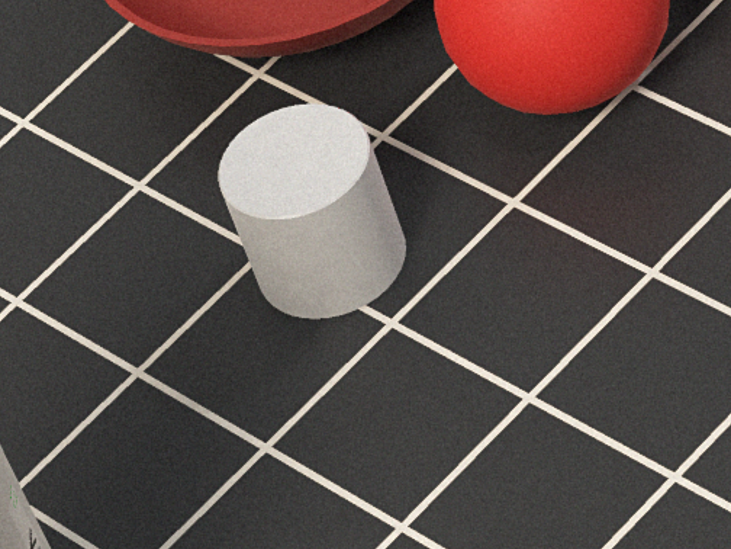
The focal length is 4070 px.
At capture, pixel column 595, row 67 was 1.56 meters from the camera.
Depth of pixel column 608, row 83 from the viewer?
1.57 meters.

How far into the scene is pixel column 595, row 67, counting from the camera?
1.56 meters.

